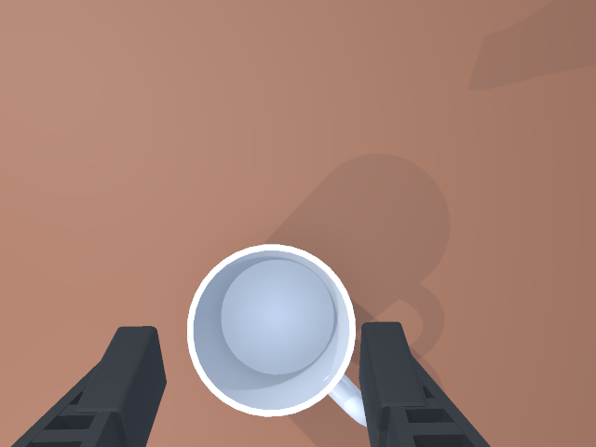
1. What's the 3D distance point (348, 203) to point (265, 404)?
Approximately 15 cm.
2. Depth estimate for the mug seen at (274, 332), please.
It's roughly 30.9 cm from the lens.
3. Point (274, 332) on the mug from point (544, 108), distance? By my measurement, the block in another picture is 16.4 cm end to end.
25 cm or so.
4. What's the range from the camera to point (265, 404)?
It's about 23 cm away.
